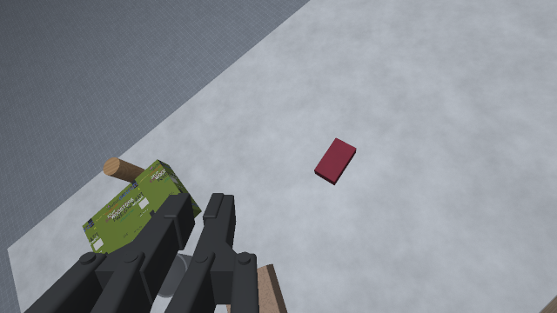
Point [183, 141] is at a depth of 594 mm.
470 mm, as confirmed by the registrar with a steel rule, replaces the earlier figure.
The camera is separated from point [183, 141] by 470 mm.
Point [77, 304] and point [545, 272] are 442 mm apart.
